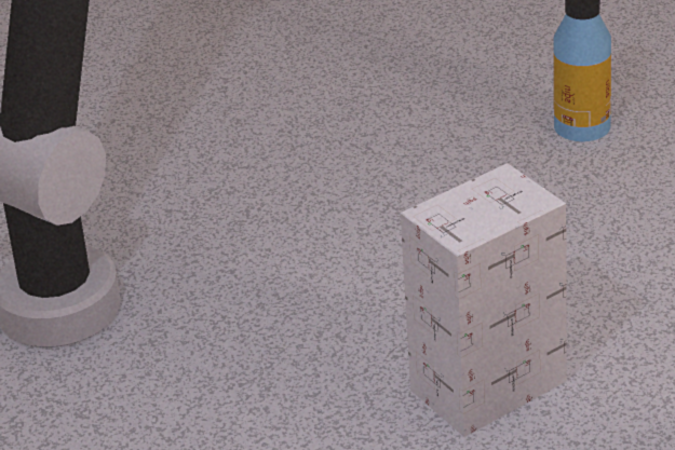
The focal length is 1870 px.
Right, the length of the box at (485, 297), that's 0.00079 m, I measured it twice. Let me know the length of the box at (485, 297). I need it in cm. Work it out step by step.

0.00079 m can't be right, so I'll go by the picture.
Distance ≈ 131.6 cm
Edges: (481, 176), (494, 419)
Size in the image = √((494 - 481)² + (419 - 176)²) = 243 px
Real size = distance · size in the image / focal length = 131.6 · 243 / 1870 = 17.1 cm
